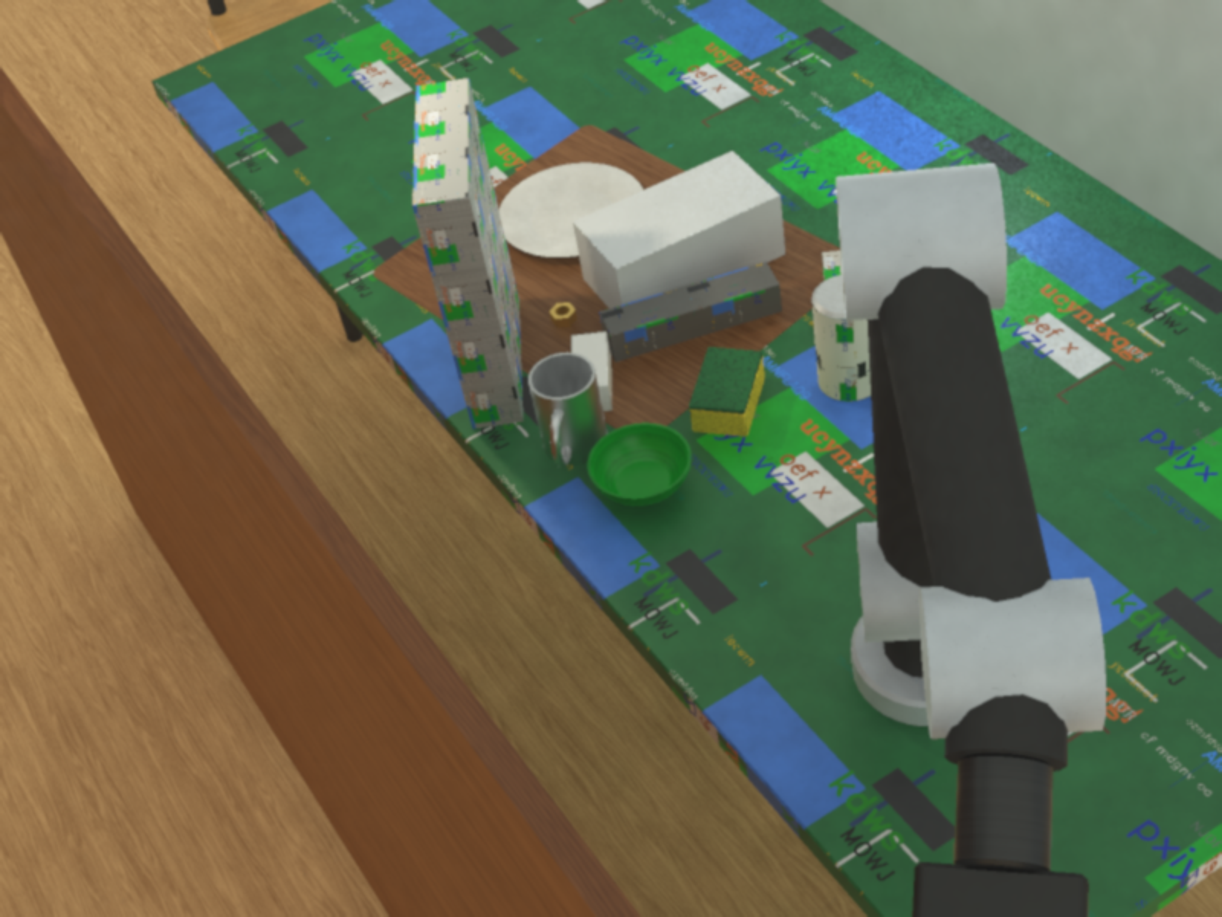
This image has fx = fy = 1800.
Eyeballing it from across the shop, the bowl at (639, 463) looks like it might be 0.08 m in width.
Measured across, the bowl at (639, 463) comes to 0.1 m.
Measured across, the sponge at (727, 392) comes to 0.07 m.
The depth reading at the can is 1.8 m.
